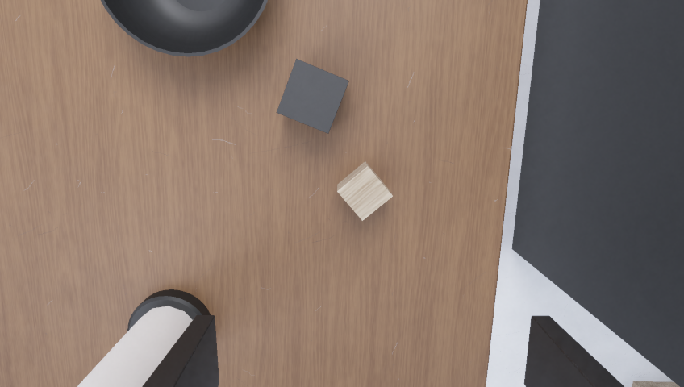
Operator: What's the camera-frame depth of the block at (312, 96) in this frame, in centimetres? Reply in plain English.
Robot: The camera is 39.2 centimeters from the block at (312, 96).
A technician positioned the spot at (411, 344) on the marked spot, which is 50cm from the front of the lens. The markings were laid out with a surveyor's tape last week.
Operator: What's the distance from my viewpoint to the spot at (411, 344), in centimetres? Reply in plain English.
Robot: From what you told me, 50 centimeters.
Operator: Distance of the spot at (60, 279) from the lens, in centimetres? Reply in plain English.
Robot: The depth is 48 centimeters.
